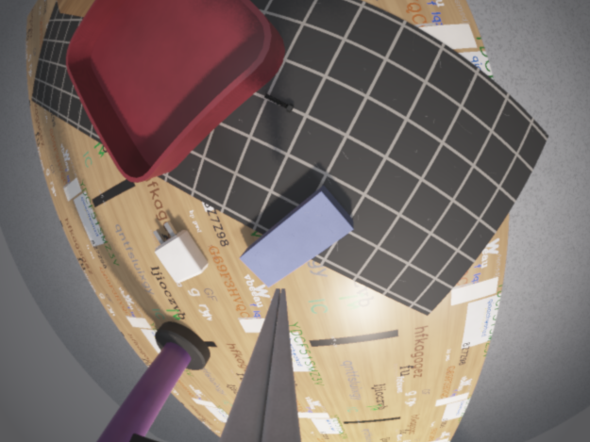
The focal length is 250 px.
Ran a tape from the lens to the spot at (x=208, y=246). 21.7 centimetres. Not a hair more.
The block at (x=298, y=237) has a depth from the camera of 17.5 centimetres.
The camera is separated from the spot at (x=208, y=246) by 21.7 centimetres.
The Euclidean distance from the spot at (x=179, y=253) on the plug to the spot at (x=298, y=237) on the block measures 11 centimetres.
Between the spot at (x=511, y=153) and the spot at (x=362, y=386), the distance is 29.1 centimetres.
